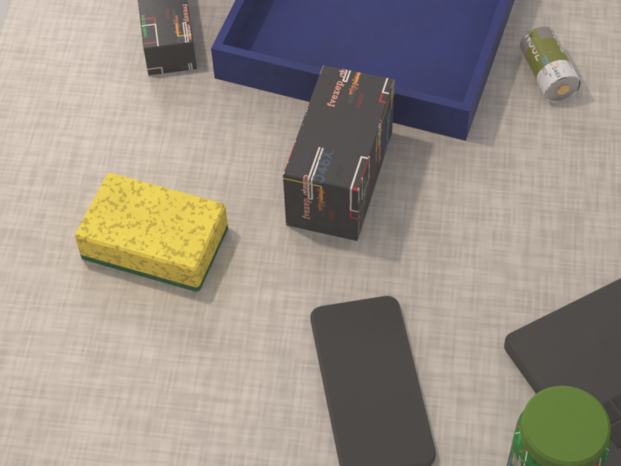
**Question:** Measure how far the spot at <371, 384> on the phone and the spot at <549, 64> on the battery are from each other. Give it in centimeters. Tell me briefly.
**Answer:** Estimated: 33.9 cm.

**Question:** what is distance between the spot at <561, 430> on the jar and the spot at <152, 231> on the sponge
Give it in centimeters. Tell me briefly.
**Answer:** They're about 37 cm apart.

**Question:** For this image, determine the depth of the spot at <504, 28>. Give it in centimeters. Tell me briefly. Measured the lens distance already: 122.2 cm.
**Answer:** Depth: 122.2 cm.

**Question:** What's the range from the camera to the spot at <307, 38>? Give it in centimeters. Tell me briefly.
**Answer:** Depth: 122.2 cm.

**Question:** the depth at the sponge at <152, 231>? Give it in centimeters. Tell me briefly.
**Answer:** 106.6 cm.

